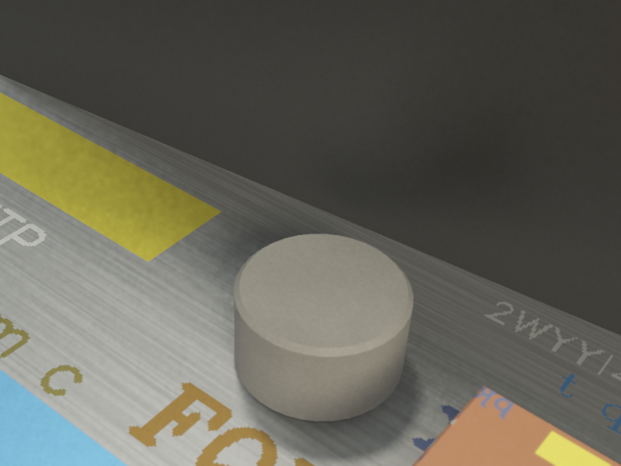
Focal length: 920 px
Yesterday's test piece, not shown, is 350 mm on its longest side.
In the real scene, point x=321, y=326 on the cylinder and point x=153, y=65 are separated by 121 mm, point to point.
